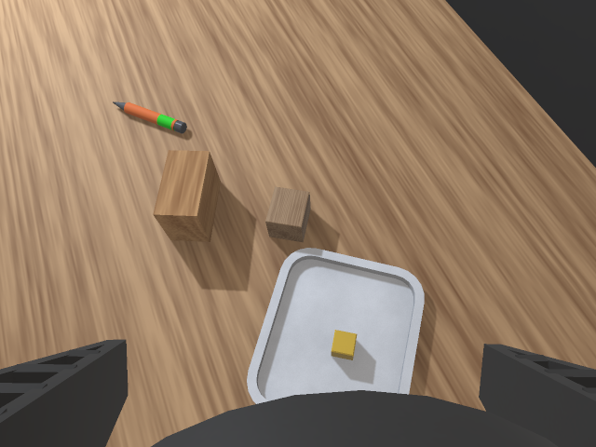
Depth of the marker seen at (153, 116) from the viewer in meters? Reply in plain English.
The scene depth at the marker seen at (153, 116) is 0.529 m.
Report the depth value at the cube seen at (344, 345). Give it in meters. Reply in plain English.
The distance from the camera to the cube seen at (344, 345) is 0.392 m.
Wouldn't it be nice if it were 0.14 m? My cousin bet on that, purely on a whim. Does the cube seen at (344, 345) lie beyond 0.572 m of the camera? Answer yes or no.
no
